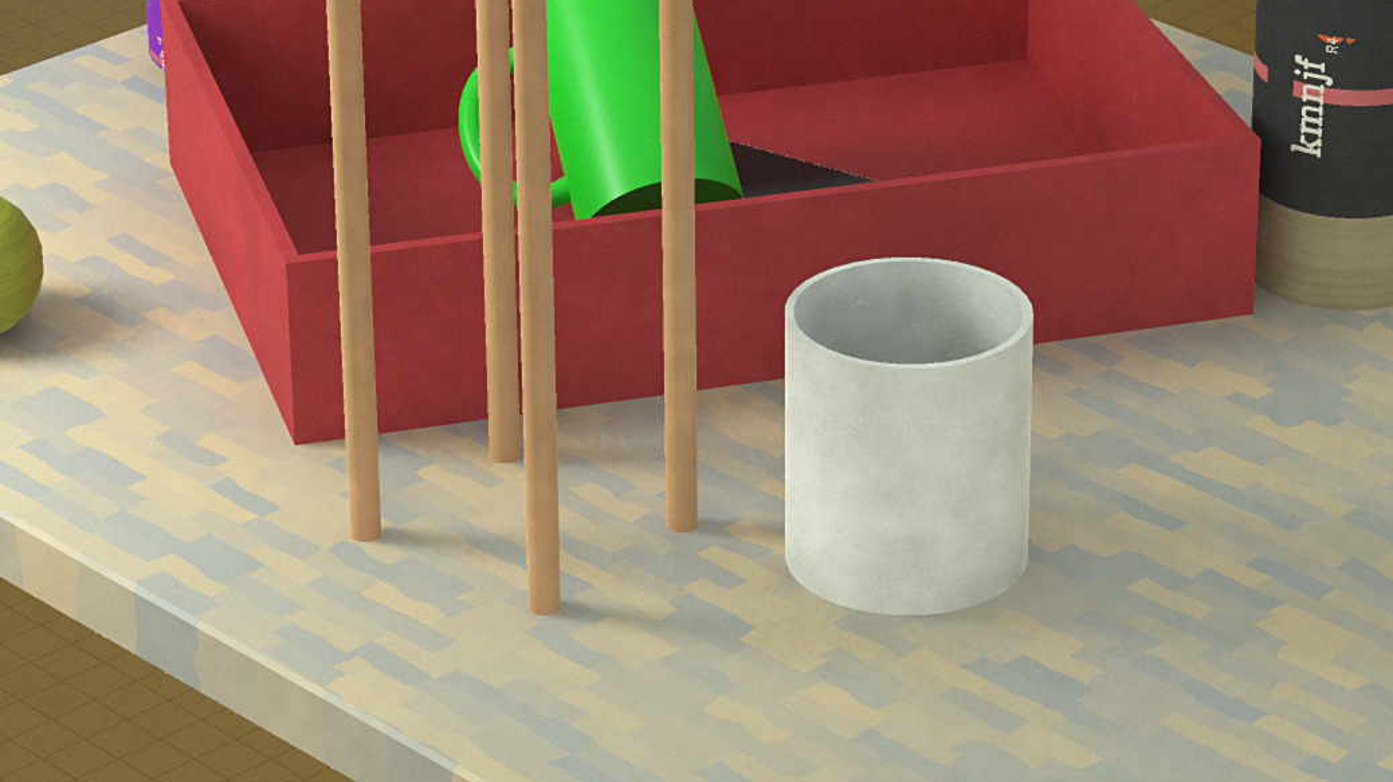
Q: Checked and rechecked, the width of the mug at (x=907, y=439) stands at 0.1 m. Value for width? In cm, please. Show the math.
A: Physical span = 10.0 cm (your figure)
No estimate is needed, so the answer is 10.0 cm.
